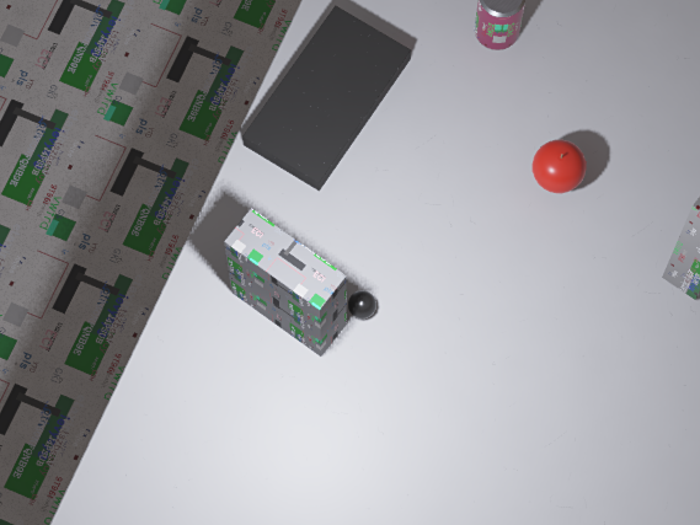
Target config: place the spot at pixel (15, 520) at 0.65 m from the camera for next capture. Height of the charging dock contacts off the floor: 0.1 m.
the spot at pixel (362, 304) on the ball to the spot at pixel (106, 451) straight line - 0.4 m
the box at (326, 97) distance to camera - 3.25 m
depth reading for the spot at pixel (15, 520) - 3.93 m
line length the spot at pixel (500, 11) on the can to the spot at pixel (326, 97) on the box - 0.27 m
